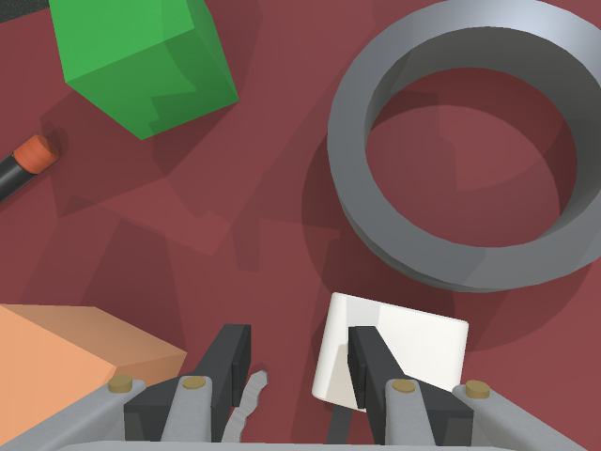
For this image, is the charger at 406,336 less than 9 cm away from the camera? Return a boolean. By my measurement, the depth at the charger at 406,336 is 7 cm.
True
